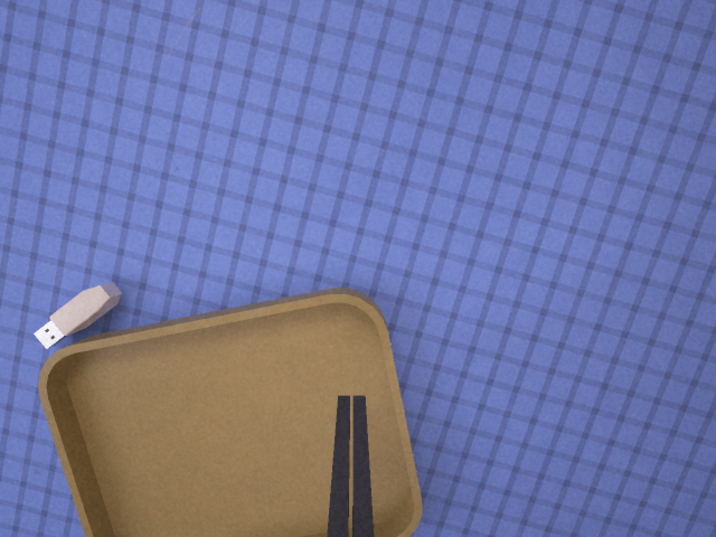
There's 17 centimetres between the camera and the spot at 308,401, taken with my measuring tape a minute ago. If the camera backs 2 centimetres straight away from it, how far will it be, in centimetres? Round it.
19

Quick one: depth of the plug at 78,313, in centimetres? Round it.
16

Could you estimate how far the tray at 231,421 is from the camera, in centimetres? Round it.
17

